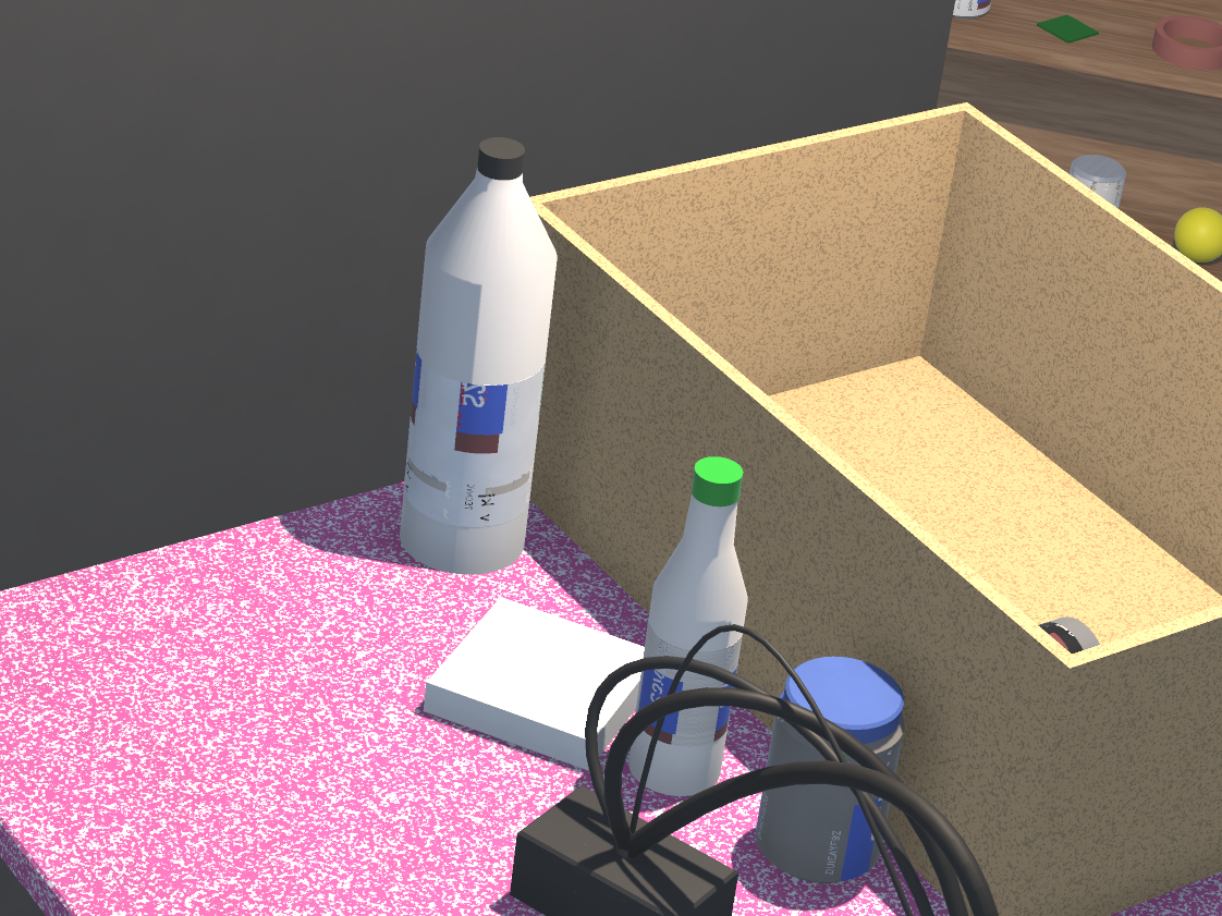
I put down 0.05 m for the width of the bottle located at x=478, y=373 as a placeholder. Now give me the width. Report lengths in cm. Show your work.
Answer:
Distance ≈ 230.3 cm
Edges: (416, 349), (545, 361)
Size in the image = √((545 − 416)² + (361 − 349)²) = 130 px
Focal length ≈ 3420 px
True size = distance × size in the image ÷ focal length = 230.3 × 130 ÷ 3420 = 8.8 cm
